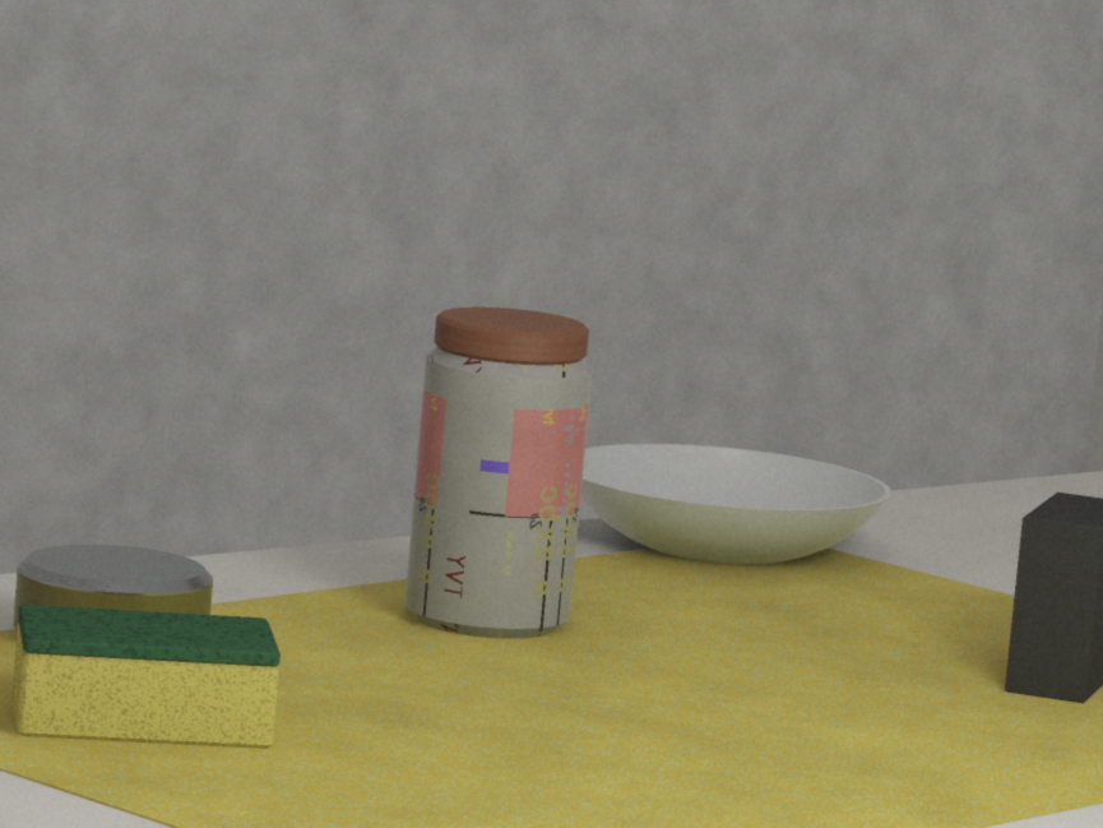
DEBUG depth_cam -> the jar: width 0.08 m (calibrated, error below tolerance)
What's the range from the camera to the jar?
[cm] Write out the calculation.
True span ≈ 8.0 cm, as given
Endpoints: (417, 465), (582, 480)
Span in pixels = √((582 − 417)² + (480 − 465)²) = 166 px
Focal length ≈ 5360 px
Depth = focal length × true span ÷ span in pixels = 5360 × 8.0 ÷ 166 = 258.3 cm
